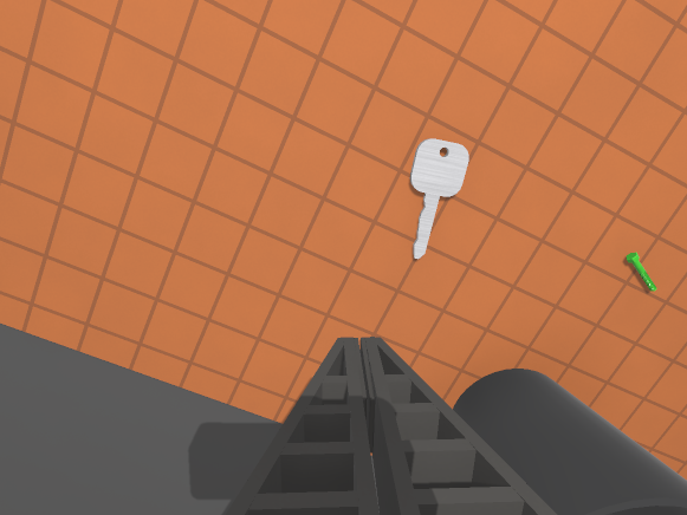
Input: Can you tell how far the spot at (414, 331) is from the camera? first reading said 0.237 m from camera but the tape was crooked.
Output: 0.211 m
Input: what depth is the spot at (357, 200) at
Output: 0.192 m
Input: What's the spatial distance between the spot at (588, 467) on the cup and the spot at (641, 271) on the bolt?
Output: 0.105 m
